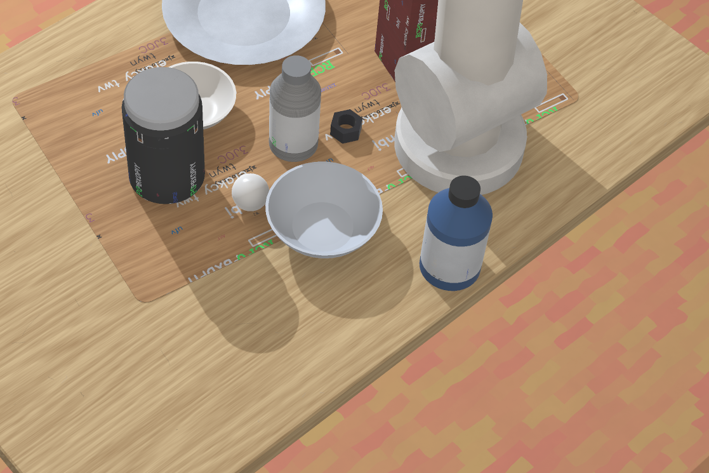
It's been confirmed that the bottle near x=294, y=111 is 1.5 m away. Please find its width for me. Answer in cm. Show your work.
Depth ~ 150.0 cm (your figure)
Edge pixels: (269, 107), (320, 109)
Apparent size = sqrt((320 - 269)**2 + (109 - 107)**2) = 51 px
Focal length ~ 1460 px
Physical size = depth * apparent size / focal length = 150.0 * 51 / 1460 = 5.2 cm
